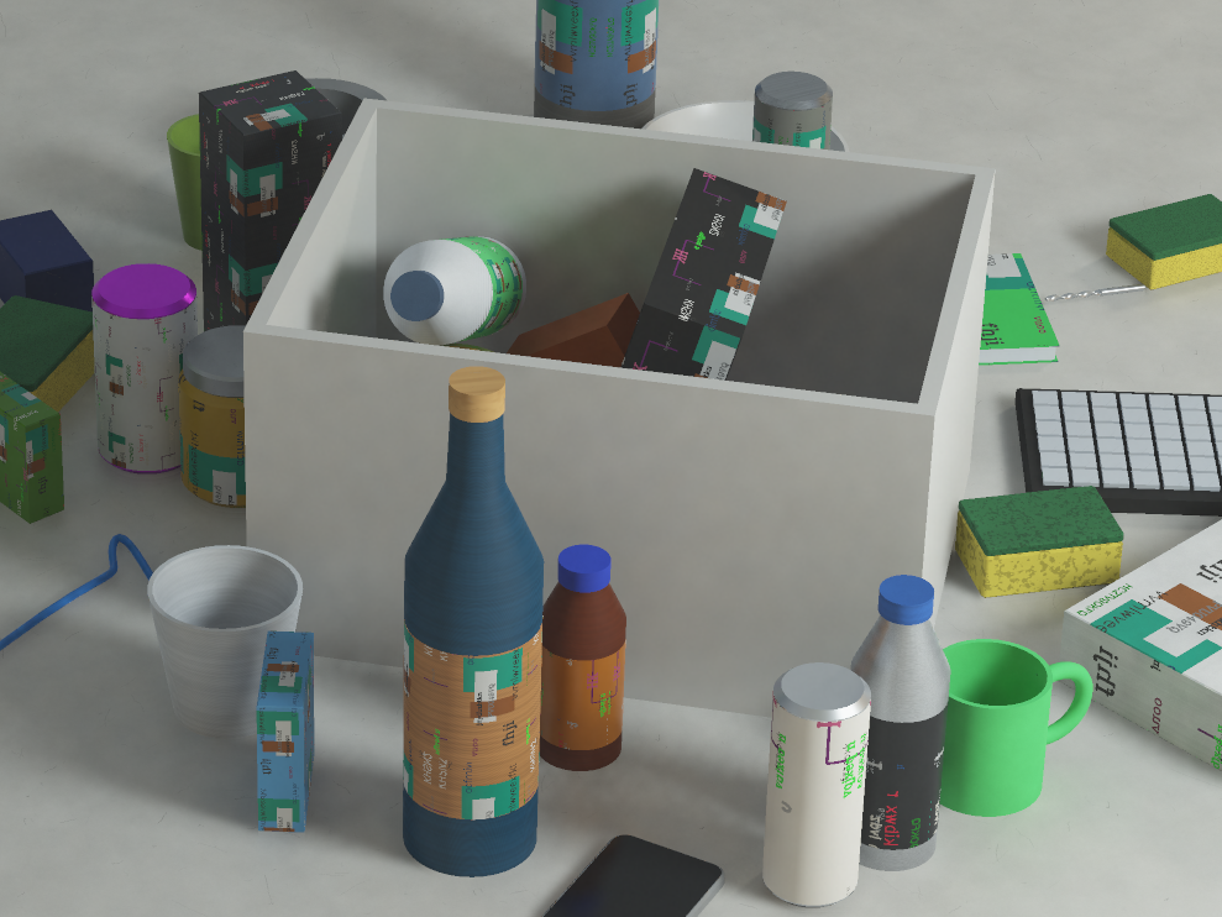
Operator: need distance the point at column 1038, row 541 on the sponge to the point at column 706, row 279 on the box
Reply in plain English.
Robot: Measured point to point, the point at column 1038, row 541 on the sponge and the point at column 706, row 279 on the box are 0.27 metres apart.
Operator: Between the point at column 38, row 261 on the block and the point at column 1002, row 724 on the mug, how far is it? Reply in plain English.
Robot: The 3D distance between the point at column 1002, row 724 on the mug and the point at column 38, row 261 on the block comes to 0.8 metres.
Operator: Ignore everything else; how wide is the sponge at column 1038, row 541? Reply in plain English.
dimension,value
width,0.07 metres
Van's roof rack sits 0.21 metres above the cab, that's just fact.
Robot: The span of the sponge at column 1038, row 541 from edge to edge is 0.07 metres.
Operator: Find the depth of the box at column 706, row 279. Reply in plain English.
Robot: The range from the camera to the box at column 706, row 279 is 2.83 metres.
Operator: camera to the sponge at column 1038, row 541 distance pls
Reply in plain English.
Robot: The distance from the camera to the sponge at column 1038, row 541 is 2.9 metres.
